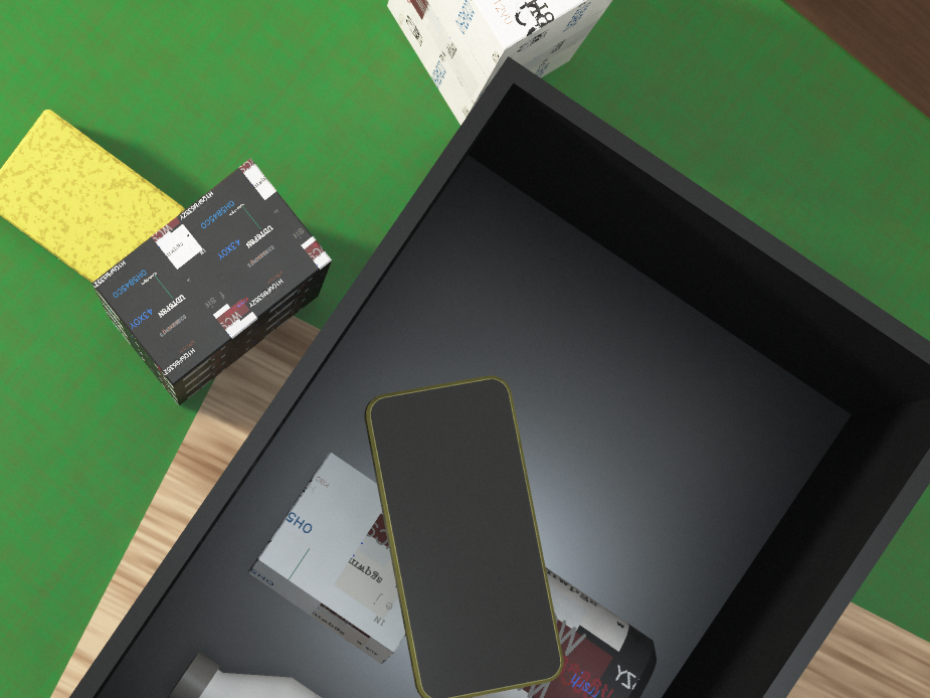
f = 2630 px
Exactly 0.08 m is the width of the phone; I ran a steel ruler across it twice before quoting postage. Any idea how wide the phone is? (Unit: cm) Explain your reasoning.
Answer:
Actual span = 8.0 cm (as stated)
There's nothing to calculate: the width is 8.0 cm.
